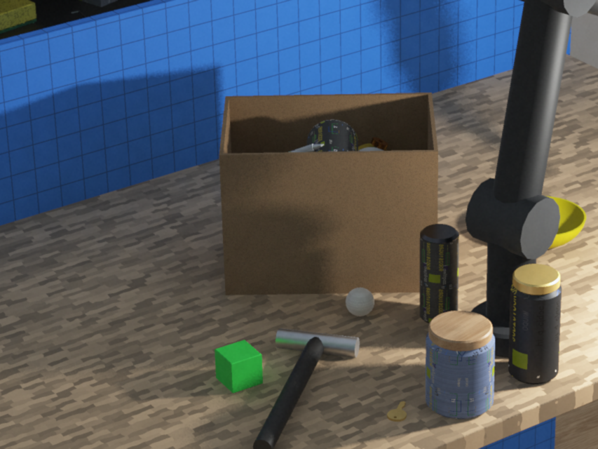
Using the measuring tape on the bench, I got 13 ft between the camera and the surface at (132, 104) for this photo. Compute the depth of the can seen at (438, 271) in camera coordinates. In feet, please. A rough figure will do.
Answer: 11
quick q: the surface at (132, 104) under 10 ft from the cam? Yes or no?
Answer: no
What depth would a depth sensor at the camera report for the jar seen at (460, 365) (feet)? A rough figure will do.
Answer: 11
